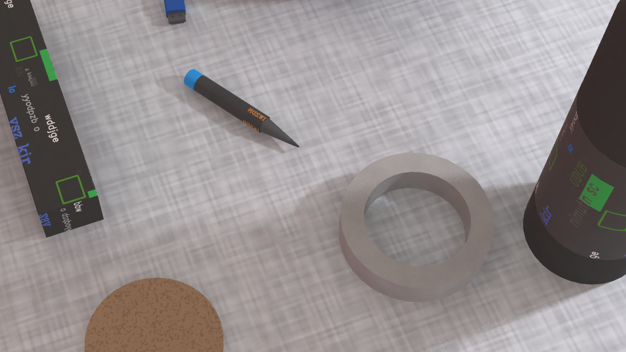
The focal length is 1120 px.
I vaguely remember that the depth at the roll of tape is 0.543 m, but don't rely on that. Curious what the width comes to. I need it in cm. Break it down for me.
Depth ≈ 79.3 cm
Edge pixels: (341, 212), (491, 242)
Apparent span = sqrt((491 - 341)^2 + (242 - 212)^2) = 153 px
Physical span = depth * apparent span / focal length = 79.3 * 153 / 1120 = 10.8 cm
